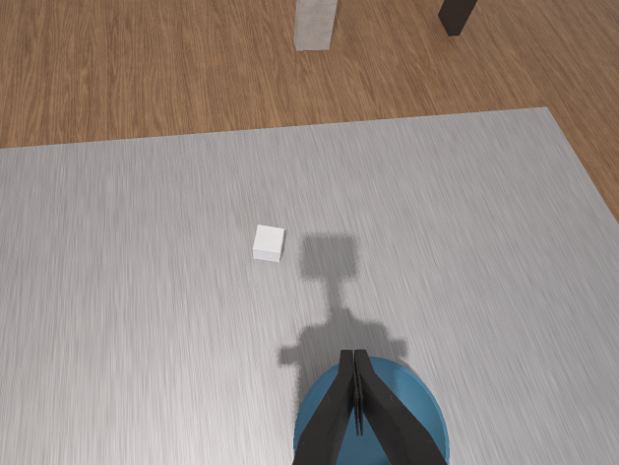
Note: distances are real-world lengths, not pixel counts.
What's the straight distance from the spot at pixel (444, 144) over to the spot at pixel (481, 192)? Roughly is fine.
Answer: 7 centimeters
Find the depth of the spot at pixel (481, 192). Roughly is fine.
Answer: 40 centimeters
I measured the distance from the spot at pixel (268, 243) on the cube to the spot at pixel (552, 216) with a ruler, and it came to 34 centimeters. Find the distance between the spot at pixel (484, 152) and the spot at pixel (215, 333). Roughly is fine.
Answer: 38 centimeters
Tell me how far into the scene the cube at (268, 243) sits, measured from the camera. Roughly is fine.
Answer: 33 centimeters
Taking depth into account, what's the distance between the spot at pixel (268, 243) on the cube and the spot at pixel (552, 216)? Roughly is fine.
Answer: 34 centimeters
